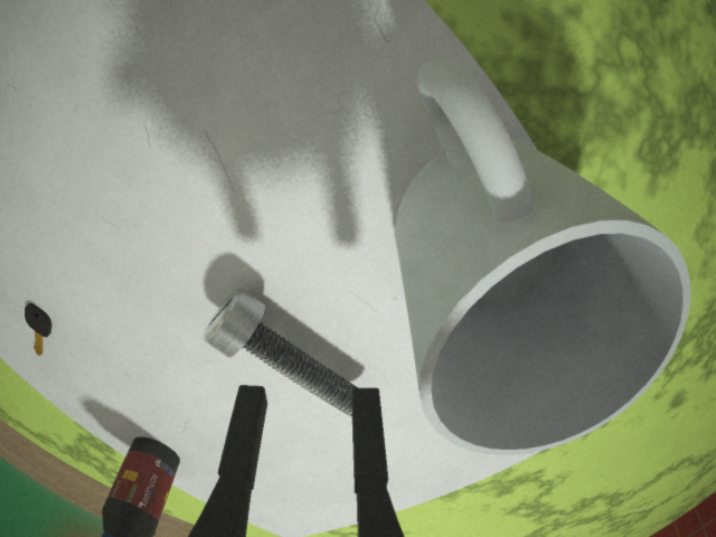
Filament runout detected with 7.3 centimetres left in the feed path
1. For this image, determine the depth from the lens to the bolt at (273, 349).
16.8 centimetres.
